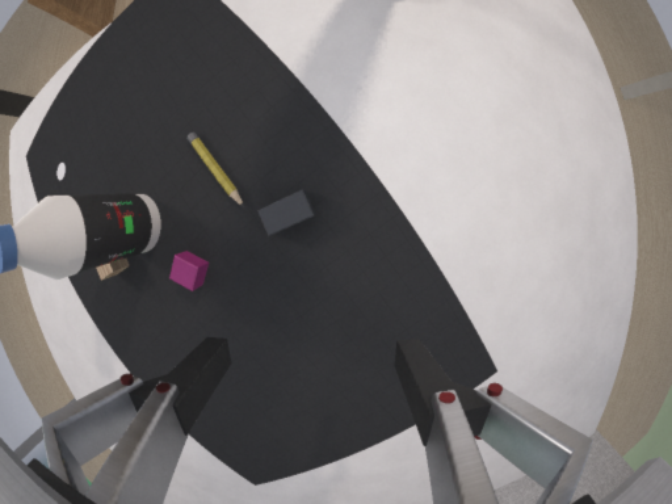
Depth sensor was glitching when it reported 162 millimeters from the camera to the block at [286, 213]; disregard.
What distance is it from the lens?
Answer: 209 millimeters.
